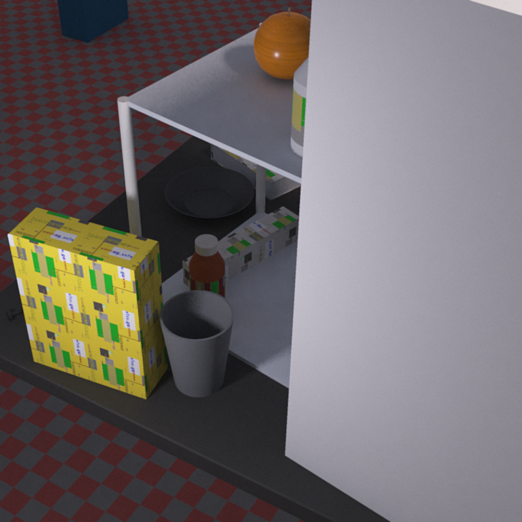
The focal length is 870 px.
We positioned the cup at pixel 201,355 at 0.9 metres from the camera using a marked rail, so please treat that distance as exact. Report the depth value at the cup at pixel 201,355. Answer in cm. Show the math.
Depth = 90.0 cm (as stated)
There's nothing to calculate: the depth is 90.0 cm.
